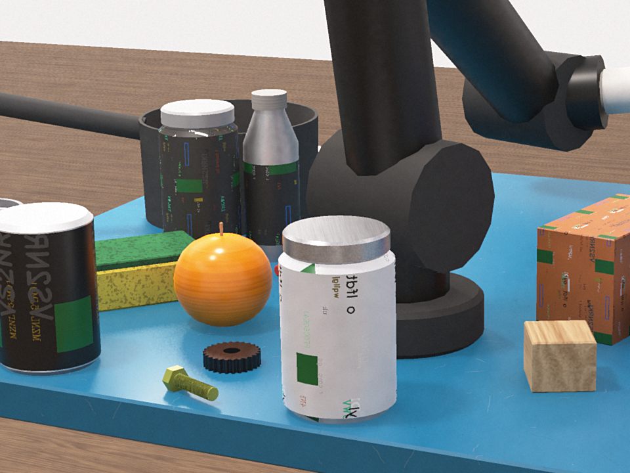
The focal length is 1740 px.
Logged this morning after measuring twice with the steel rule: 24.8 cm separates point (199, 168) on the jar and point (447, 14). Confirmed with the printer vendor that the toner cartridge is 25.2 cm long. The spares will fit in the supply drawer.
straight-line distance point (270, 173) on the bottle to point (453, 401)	37.8 cm.
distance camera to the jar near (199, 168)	145.7 cm.
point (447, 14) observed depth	137.2 cm.
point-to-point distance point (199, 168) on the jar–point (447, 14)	24.8 cm.
